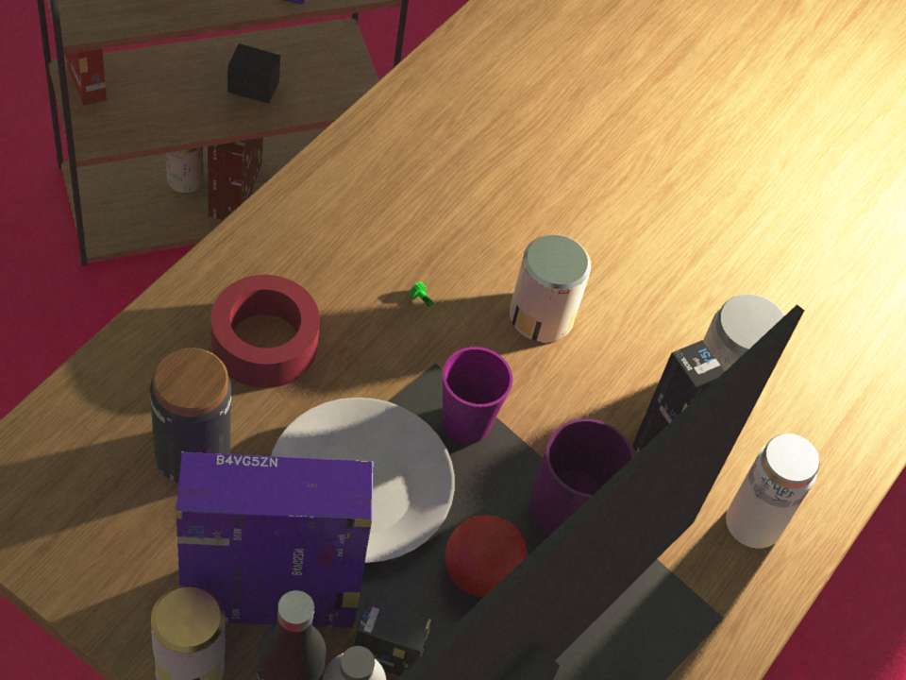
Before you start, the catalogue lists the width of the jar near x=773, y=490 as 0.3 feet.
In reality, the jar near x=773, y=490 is 0.3 feet wide.
